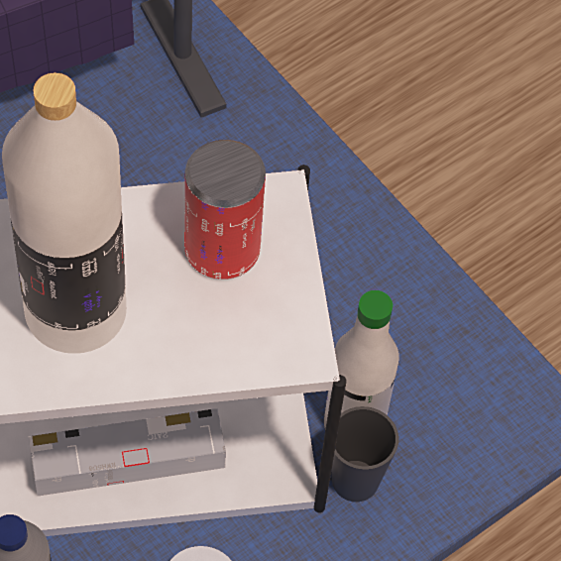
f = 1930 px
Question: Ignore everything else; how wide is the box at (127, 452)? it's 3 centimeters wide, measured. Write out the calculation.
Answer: True size = 3.0 cm (from the question)
There's nothing to calculate: the width is 3.0 cm.
